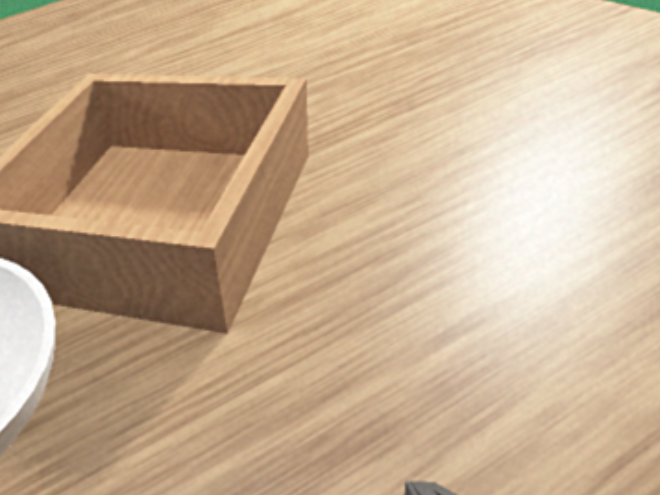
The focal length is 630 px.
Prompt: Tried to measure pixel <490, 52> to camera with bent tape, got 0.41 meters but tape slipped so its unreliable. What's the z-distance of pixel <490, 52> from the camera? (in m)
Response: Roughly 0.388 meters.

